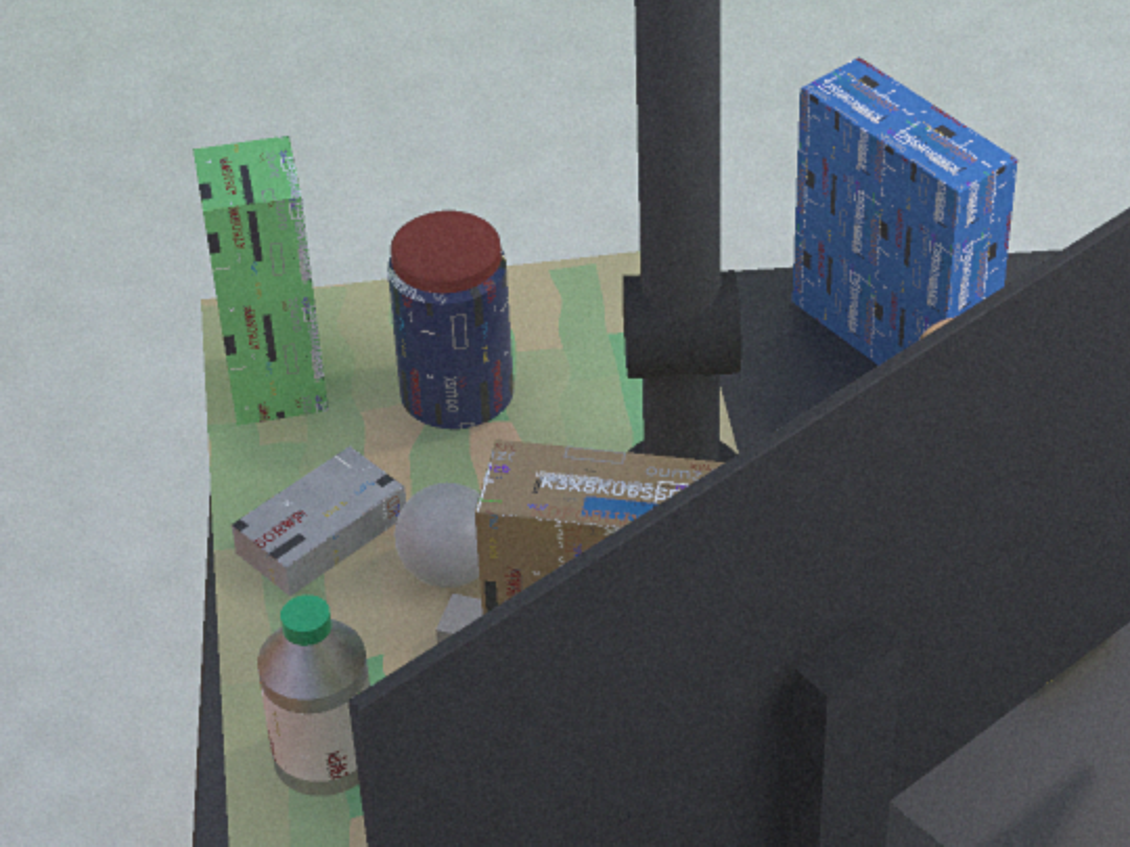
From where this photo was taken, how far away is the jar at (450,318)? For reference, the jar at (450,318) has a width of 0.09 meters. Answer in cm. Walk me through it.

True size = 9.0 cm (your figure)
Edge pixels: (394, 325), (509, 314)
Size in the image = √((509 − 394)² + (325 − 314)²) = 116 px
Focal length ≈ 2600 px
Distance = focal length × true size / size in the image = 2600 × 9.0 / 116 = 201.7 cm
